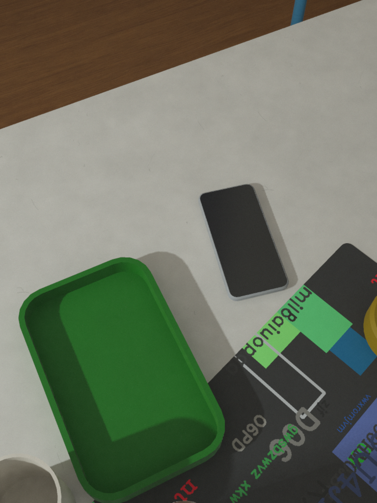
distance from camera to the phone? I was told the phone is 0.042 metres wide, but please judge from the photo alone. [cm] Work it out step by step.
Real span ≈ 7.2 cm
Edges: (214, 250), (270, 232)
Apparent span = √((270 - 214)² + (250 - 232)²) = 59 px
Focal length ≈ 640 px
Distance from the camera = focal length × real span / apparent span = 640 × 7.2 / 59 = 78.1 cm
